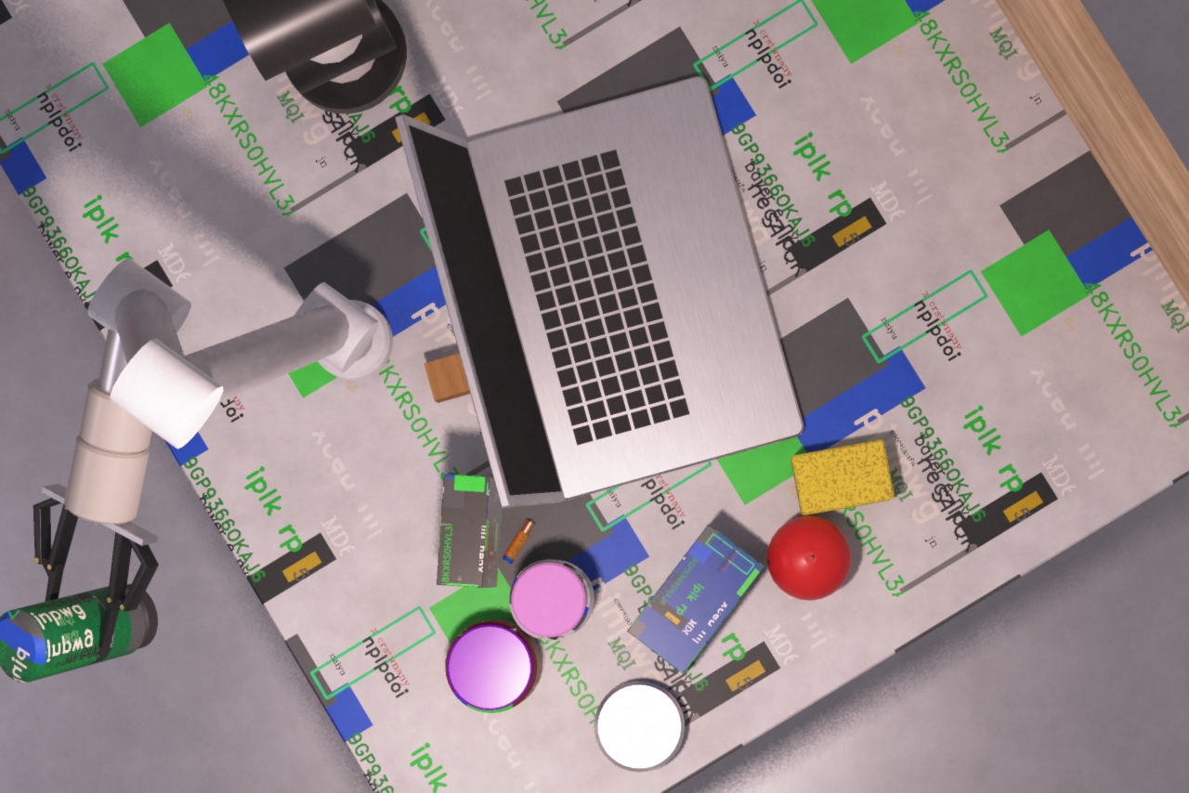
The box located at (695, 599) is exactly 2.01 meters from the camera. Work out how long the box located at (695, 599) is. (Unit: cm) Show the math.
Depth = 201.0 cm (given)
Opposite edges: (654, 652), (736, 545)
Apparent span = √((736 − 654)² + (652 − 545)²) = 135 px
Focal length ≈ 2790 px
True span = depth × apparent span / focal length = 201.0 × 135 / 2790 = 9.7 cm
